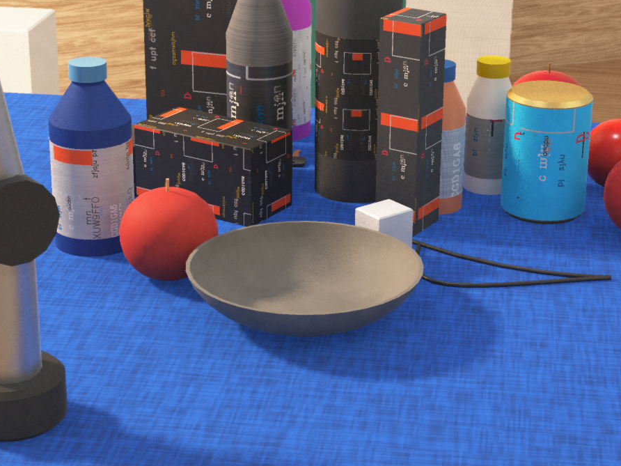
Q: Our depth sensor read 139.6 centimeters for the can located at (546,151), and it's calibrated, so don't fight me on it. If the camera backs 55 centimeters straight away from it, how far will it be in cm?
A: That comes to 194.6 centimeters.
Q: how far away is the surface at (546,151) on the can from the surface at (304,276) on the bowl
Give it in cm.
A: Straight line: 27.2 centimeters.
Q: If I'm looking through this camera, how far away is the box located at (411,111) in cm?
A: 135.4 centimeters from the camera.
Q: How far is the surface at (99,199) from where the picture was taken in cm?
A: That's 132.8 centimeters.
